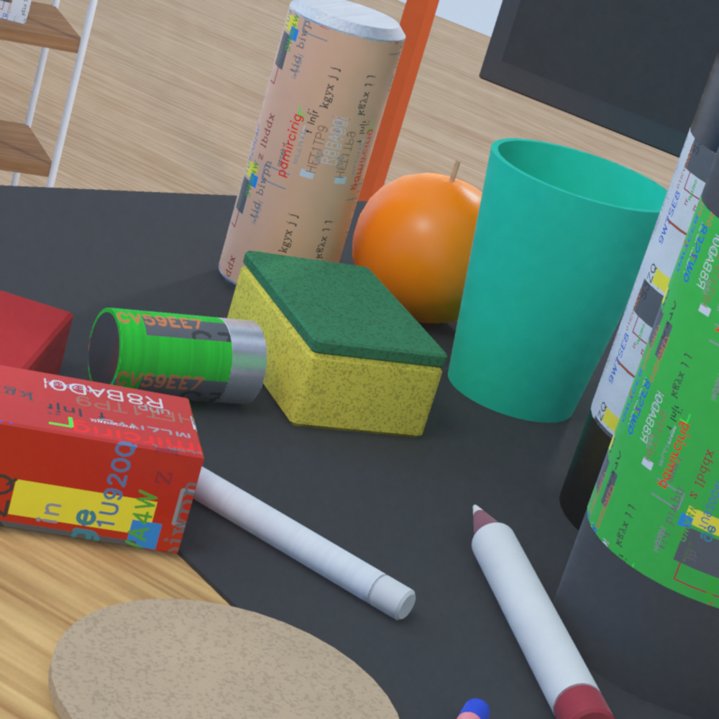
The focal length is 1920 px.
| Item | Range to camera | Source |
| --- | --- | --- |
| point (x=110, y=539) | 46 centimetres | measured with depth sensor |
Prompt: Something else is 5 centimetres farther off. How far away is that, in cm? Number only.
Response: 51

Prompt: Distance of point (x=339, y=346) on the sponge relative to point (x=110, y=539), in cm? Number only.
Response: 11.4

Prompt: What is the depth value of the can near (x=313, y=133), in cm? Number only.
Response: 62

